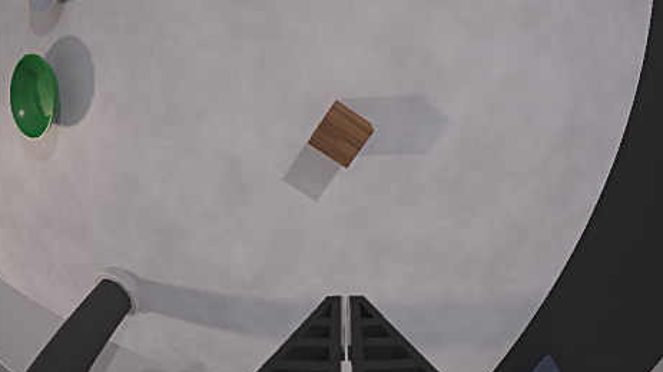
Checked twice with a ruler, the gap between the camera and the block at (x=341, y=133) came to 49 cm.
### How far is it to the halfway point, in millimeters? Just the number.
245

